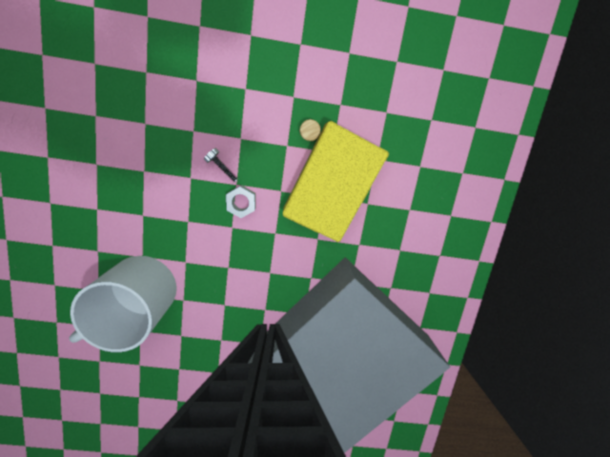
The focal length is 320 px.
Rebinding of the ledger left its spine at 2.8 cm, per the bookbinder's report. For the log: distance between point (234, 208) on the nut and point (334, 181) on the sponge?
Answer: approx. 12.2 cm
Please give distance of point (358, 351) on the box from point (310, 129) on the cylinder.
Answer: approx. 26 cm
